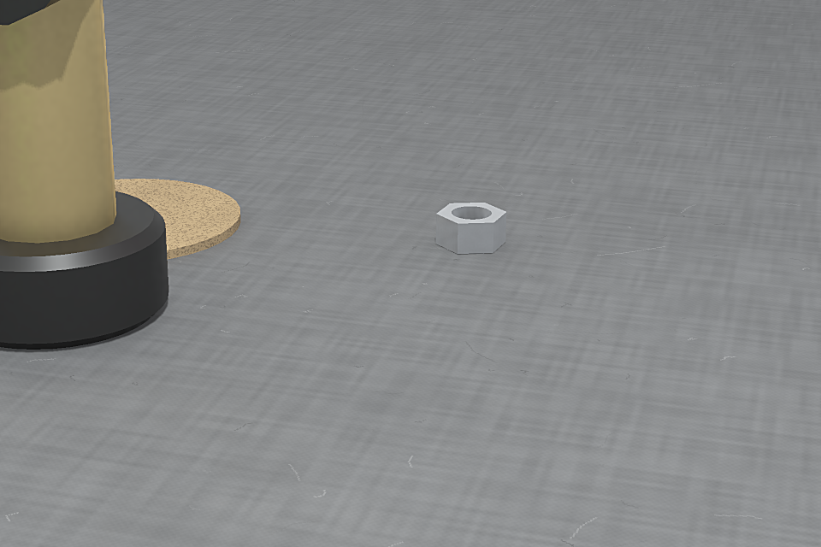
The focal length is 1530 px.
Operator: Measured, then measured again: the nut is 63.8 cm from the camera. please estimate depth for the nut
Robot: 63.8 cm.
